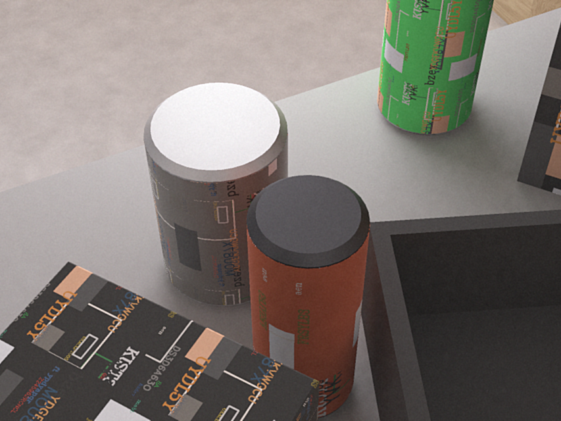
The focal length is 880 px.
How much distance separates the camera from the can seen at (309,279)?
About 36.5 cm
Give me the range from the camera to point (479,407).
About 45.8 cm
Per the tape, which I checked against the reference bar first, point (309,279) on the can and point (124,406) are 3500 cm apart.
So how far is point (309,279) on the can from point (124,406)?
I think there's been a mix-up: it looks like 12 cm, not 3500 cm.
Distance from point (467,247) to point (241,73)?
About 169.8 cm
